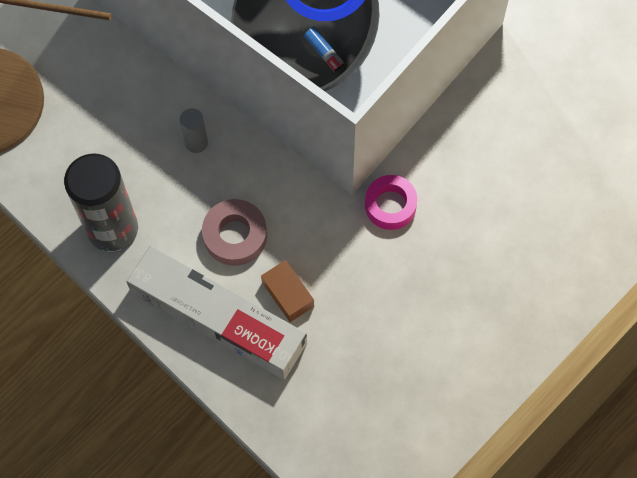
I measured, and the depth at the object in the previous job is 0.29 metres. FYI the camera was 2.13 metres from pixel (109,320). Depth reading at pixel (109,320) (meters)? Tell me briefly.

The camera is 2.13 metres from pixel (109,320).

